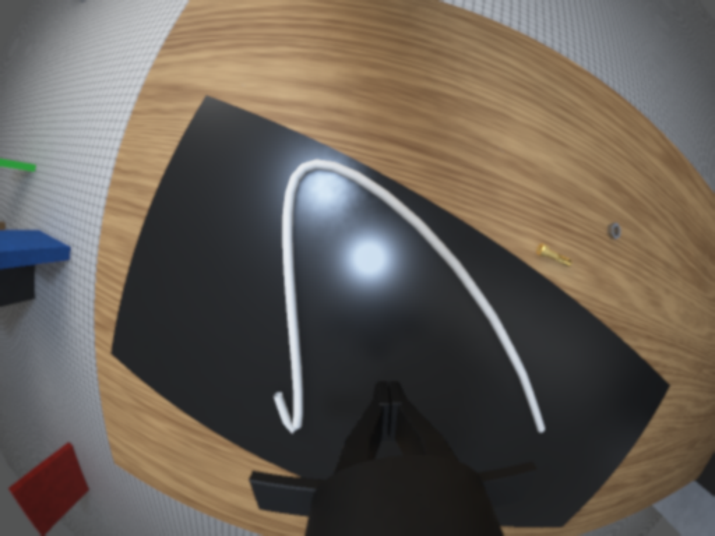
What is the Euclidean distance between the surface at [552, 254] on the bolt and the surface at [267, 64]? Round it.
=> The 3D distance between the surface at [552, 254] on the bolt and the surface at [267, 64] comes to 26cm.
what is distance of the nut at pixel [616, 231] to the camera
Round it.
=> The depth of the nut at pixel [616, 231] is 18cm.
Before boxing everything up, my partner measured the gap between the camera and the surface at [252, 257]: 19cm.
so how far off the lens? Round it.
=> The camera is separated from the surface at [252, 257] by 19cm.
